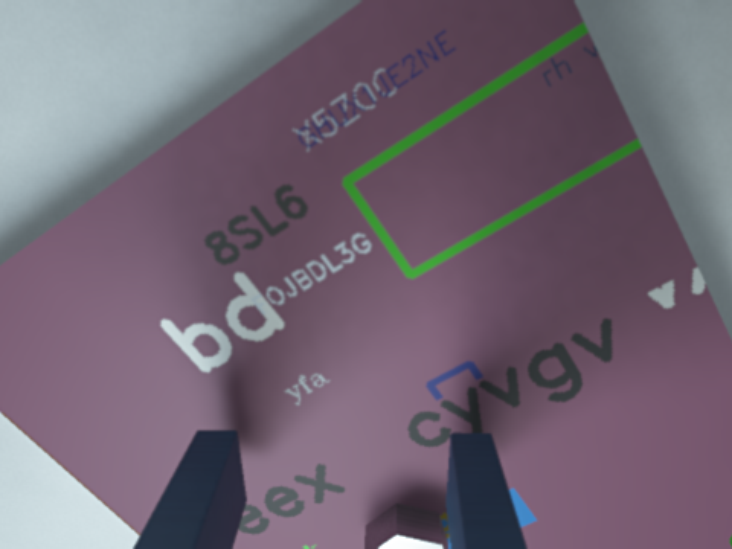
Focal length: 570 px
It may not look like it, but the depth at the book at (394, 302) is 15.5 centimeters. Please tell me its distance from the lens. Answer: No need to estimate: it's 15.5 centimeters.
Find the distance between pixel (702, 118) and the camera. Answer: 15 centimeters.
